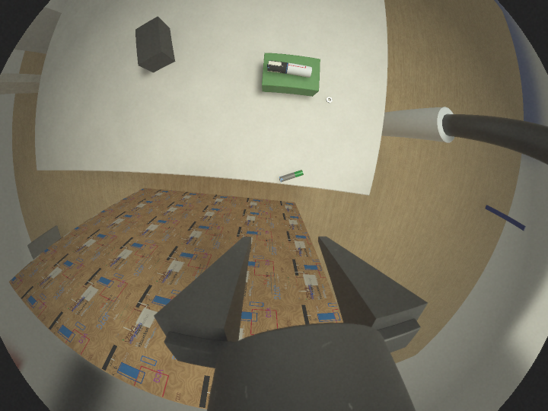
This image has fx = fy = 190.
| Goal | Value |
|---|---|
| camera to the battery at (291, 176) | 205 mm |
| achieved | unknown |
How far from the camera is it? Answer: about 335 mm
